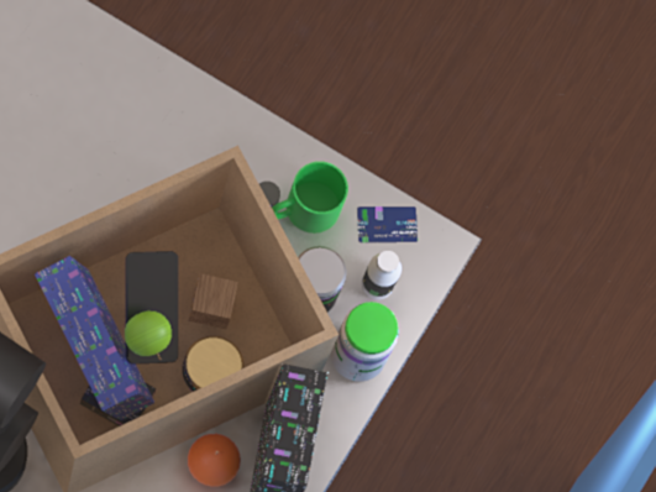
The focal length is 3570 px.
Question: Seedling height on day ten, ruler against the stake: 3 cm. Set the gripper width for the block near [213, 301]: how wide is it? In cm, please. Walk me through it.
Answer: Depth ≈ 500.6 cm
Edge pixels: (195, 297), (232, 305)
Size in pixels = √((232 - 195)² + (305 - 297)²) = 38 px
True size = depth · size in pixels / focal length = 500.6 · 38 / 3570 = 5.3 cm
